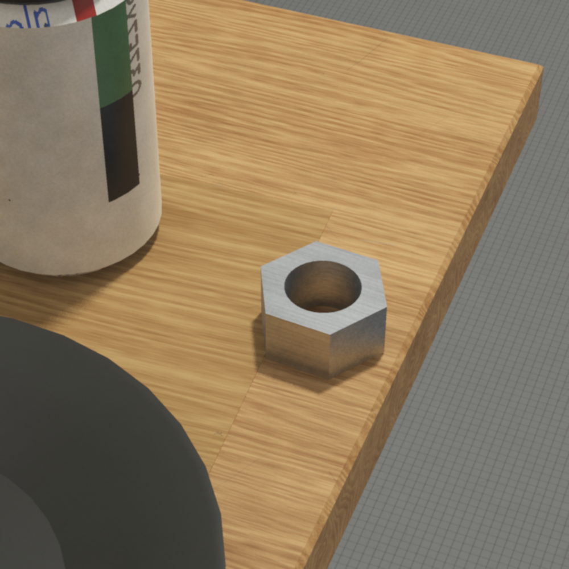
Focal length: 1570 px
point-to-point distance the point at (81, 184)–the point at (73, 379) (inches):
3
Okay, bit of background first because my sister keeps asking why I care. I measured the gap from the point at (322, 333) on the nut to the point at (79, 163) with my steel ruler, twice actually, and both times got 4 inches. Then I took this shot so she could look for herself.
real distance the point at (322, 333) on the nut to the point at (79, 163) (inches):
4
